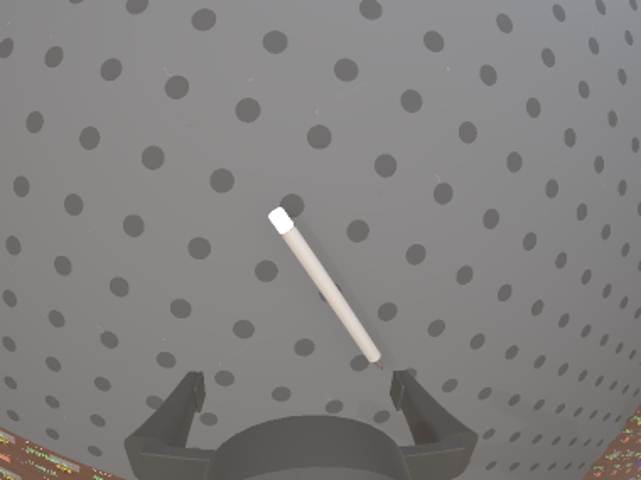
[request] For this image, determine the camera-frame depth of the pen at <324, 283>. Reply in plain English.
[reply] It's 22.2 centimeters away.
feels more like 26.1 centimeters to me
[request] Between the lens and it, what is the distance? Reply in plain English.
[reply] Its depth is about 22.2 centimeters.
